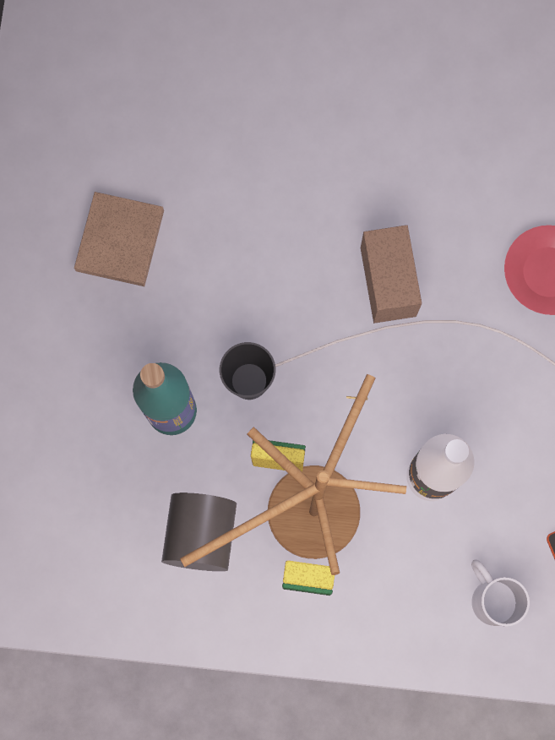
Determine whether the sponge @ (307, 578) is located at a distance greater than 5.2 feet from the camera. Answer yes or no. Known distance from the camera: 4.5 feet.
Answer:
No
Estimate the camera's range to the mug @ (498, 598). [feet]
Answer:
5.2 feet.
